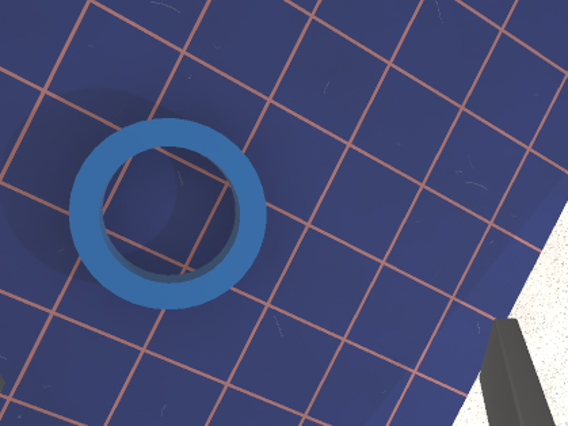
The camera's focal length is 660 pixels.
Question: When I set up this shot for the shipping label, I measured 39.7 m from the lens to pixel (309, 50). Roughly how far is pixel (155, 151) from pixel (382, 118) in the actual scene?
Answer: About 14 centimeters.

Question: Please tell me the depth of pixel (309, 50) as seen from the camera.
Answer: Roughly 39.7 centimeters. The 39.7 m figure must have the wrong number or unit.

